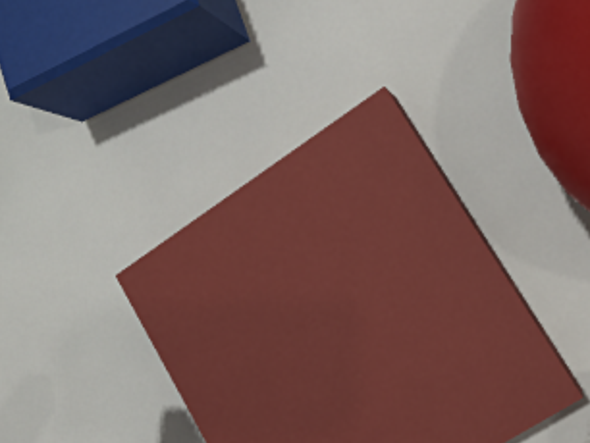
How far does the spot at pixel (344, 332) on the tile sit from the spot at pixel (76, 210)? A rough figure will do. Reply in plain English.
A string stretched from the spot at pixel (344, 332) on the tile to the spot at pixel (76, 210) would measure 3 in.

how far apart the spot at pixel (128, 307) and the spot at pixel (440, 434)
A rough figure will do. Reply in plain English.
The straight-line distance between the spot at pixel (128, 307) and the spot at pixel (440, 434) is 3 in.

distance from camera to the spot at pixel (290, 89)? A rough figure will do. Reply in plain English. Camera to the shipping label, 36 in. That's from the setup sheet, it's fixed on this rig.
The spot at pixel (290, 89) sits 7 in from the camera.

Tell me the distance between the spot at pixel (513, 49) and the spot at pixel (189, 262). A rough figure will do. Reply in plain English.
The spot at pixel (513, 49) and the spot at pixel (189, 262) are 3 in apart.

